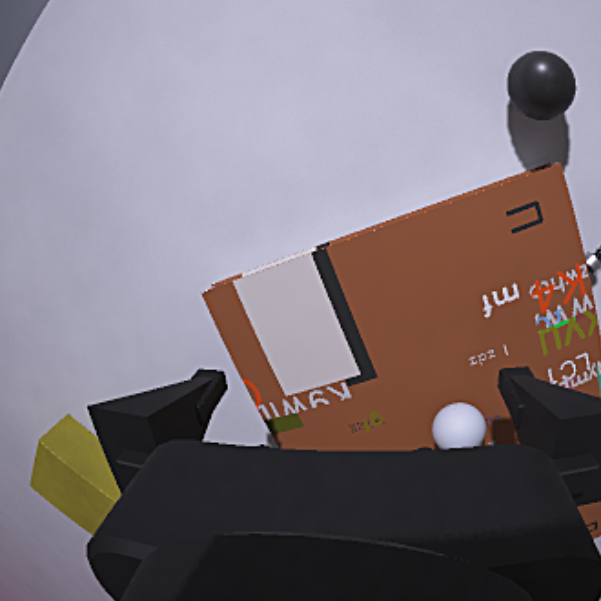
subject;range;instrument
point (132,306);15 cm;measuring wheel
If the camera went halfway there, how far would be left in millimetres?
75 mm
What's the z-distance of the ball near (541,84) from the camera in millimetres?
87 mm
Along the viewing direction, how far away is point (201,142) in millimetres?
128 mm
